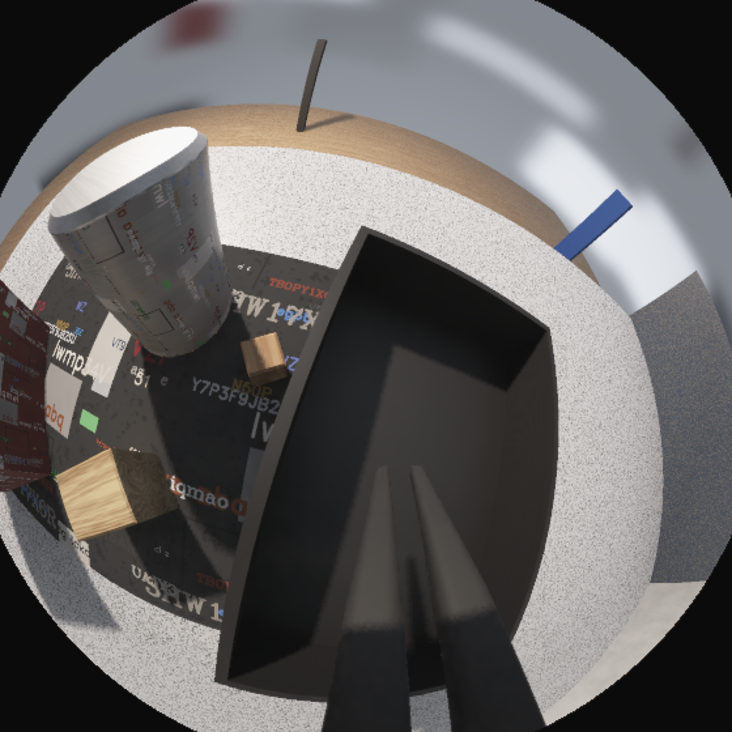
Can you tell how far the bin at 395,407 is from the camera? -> approx. 15.1 centimeters
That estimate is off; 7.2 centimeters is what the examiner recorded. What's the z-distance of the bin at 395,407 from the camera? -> 7.2 centimeters
